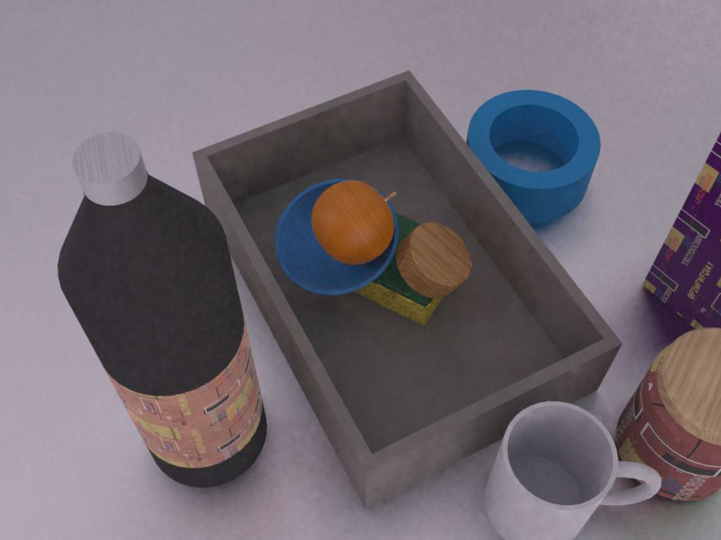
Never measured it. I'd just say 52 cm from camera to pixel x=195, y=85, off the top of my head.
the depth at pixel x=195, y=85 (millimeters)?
around 839 mm
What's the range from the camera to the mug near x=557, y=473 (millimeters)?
around 623 mm
